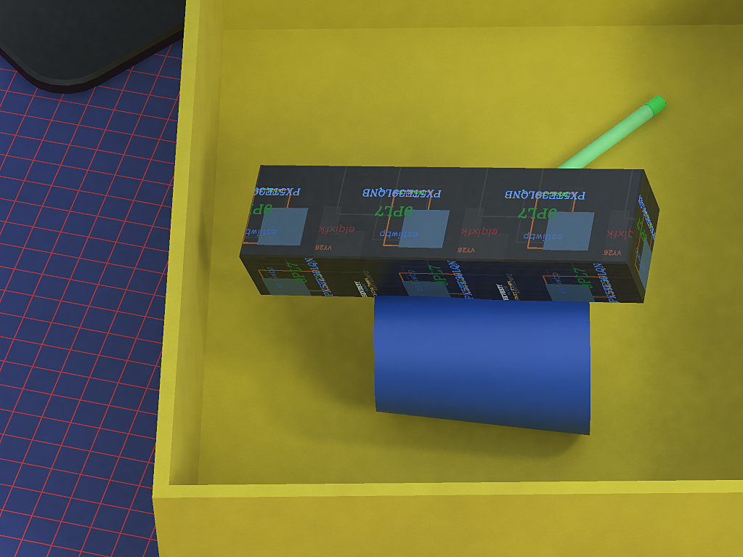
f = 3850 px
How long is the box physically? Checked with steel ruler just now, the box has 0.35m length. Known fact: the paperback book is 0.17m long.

0.35m

